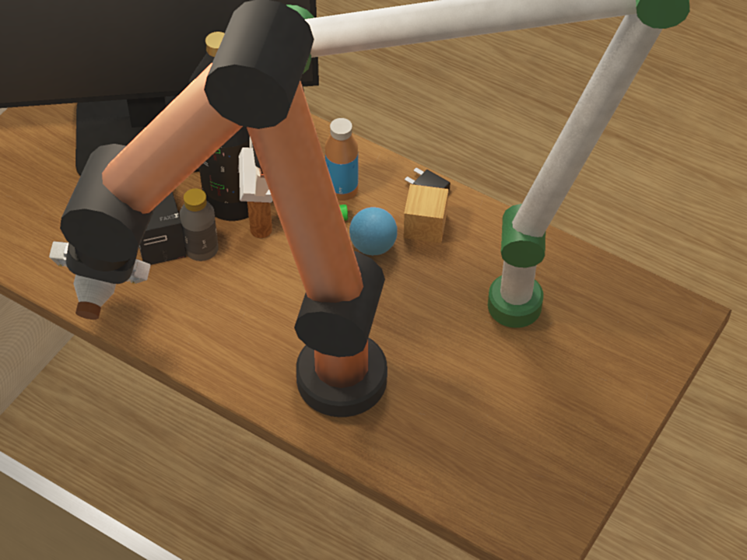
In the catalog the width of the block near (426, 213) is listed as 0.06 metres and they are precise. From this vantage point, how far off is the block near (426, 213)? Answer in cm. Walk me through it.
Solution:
Actual size ≈ 6.0 cm (from the question)
Opposite edges: (404, 210), (446, 216)
Apparent size = √((446 − 404)² + (216 − 210)²) = 42 px
Focal length ≈ 1550 px
Distance from the camera = focal length × actual size / apparent size = 1550 × 6.0 / 42 = 221.4 cm
